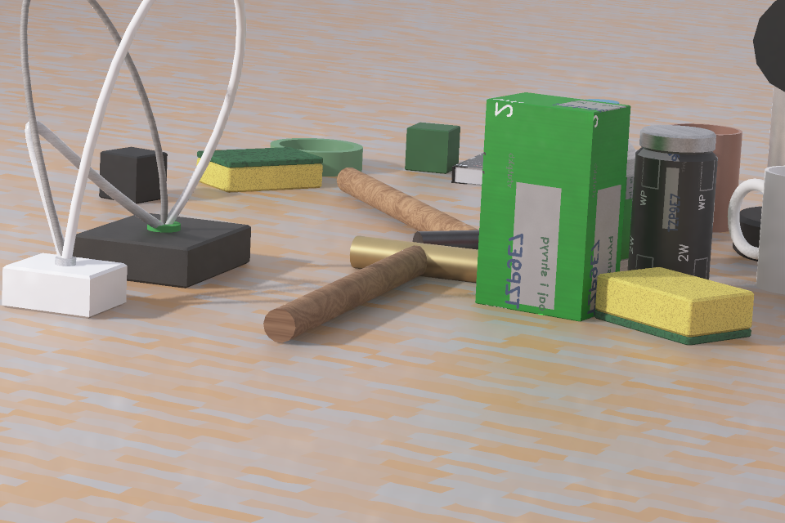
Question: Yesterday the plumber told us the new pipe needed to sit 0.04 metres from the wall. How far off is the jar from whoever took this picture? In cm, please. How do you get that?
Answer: True span: about 6.5 cm
Edges: (632, 198), (714, 204)
Span in the image = sqrt((714 - 632)^2 + (204 - 198)^2) = 82 px
Focal length: about 2610 px
Distance from the camera = focal length * true span / span in the image = 2610 * 6.5 / 82 = 206.9 cm
